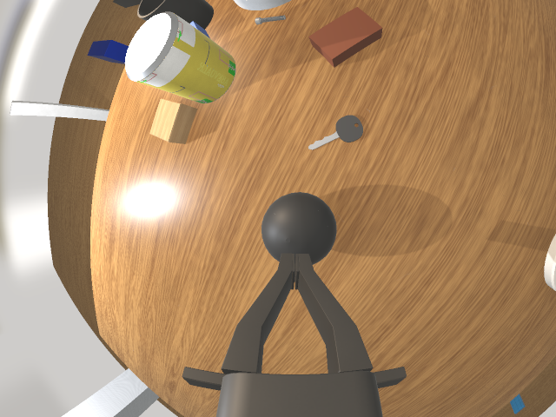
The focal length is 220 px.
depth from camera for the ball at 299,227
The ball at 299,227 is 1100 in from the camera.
It looks closer to 6.5 in, so I'd double-check that 1100 in.
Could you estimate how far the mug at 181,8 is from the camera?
7.1 in
